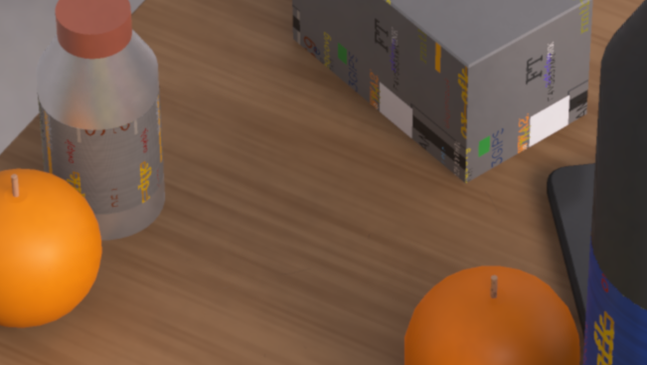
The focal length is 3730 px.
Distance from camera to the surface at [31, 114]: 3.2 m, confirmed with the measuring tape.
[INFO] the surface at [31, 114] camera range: 3.2 m.
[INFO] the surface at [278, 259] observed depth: 1.67 m.
